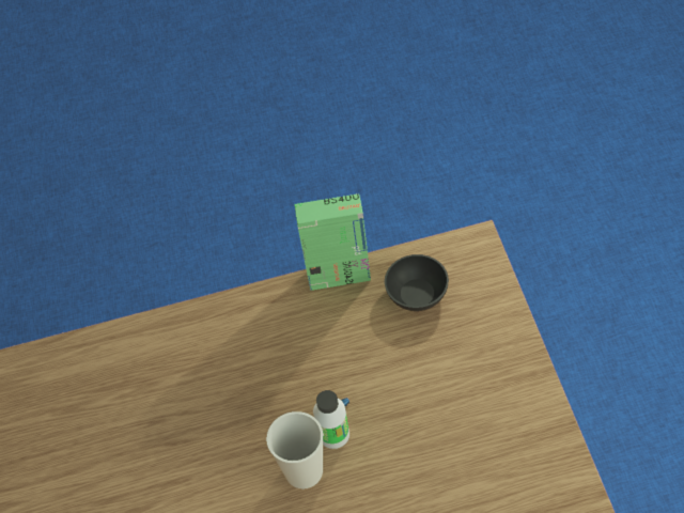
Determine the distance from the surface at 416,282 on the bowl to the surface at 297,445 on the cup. Around 0.33 metres
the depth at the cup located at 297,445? Around 1.73 metres
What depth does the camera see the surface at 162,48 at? Around 3.23 metres
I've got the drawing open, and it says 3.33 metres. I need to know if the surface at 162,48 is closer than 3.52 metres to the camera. Yes
